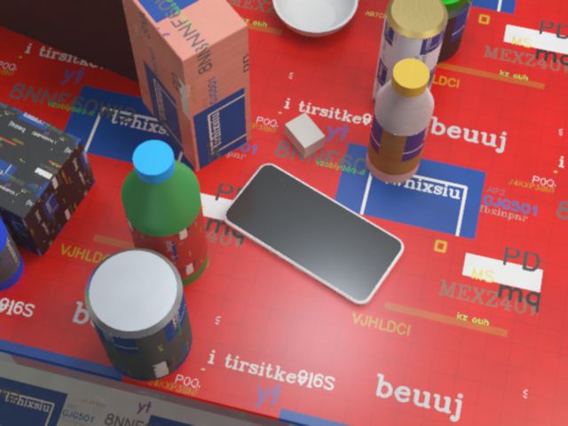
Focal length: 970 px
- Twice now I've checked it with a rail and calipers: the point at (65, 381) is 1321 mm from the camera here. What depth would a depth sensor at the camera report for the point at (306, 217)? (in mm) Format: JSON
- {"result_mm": 793}
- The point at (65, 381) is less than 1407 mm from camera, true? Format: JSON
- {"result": true}
